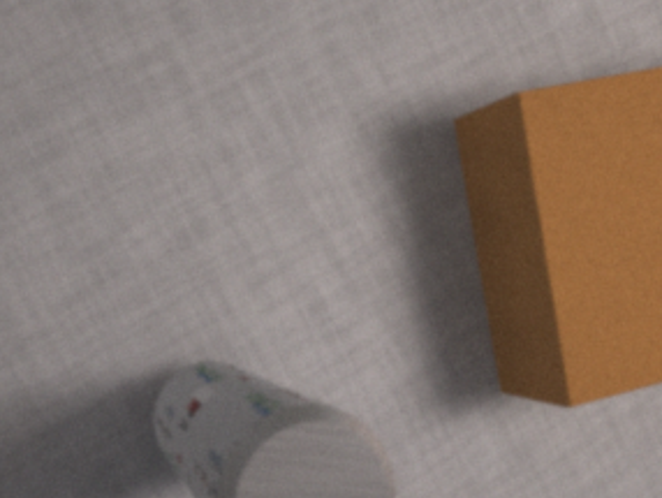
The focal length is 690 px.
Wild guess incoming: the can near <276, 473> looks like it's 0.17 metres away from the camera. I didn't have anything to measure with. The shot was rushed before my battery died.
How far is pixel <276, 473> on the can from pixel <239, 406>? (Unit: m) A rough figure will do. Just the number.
0.03
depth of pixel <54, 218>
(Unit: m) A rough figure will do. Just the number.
0.29
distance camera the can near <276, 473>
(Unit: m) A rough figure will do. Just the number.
0.18
